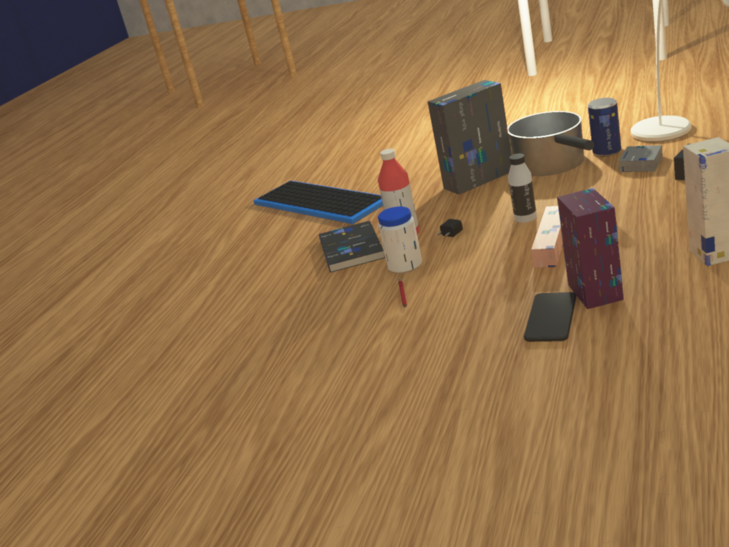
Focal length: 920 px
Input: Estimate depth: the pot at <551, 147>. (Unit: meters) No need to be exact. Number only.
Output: 2.1
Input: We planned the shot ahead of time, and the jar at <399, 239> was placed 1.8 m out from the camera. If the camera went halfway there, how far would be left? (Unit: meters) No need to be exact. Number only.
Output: 0.9
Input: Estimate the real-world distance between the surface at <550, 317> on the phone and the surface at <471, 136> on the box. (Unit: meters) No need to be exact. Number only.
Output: 0.7
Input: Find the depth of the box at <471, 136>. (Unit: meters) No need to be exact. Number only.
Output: 2.1
